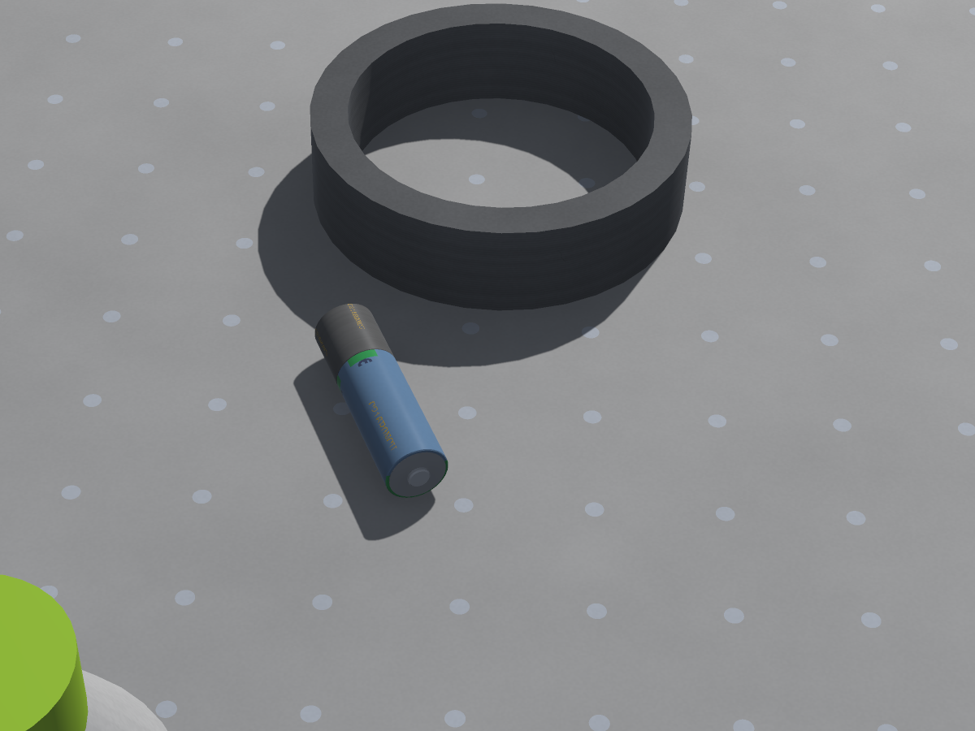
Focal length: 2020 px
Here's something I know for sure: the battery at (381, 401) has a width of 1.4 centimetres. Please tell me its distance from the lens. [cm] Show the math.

True size = 1.4 cm (from the question)
Edge pixels: (352, 414), (408, 386)
Size in the image = sqrt((408 - 352)^2 + (414 - 386)^2) = 63 px
Distance from the camera = focal length * true size / size in the image = 2020 * 1.4 / 63 = 44.9 cm
